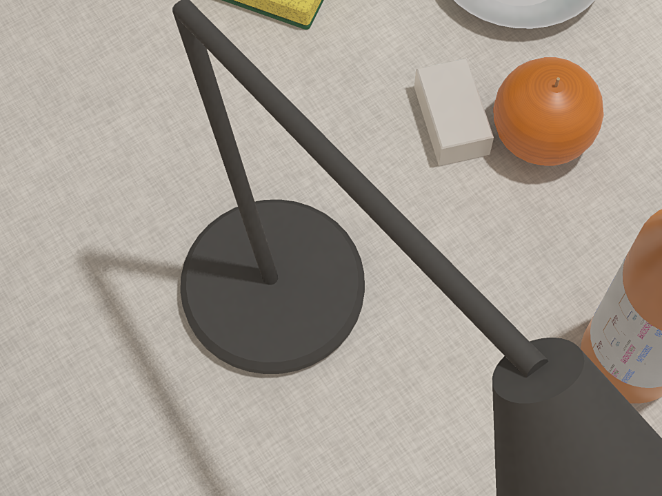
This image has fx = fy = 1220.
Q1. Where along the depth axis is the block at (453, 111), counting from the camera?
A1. Roughly 96.1 cm.

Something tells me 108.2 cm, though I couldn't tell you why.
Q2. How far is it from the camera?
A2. Roughly 96.1 cm.

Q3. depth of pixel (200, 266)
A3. Roughly 92.5 cm.

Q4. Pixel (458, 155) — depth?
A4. Roughly 96.7 cm.

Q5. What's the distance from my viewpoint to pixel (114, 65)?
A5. Roughly 101.7 cm.

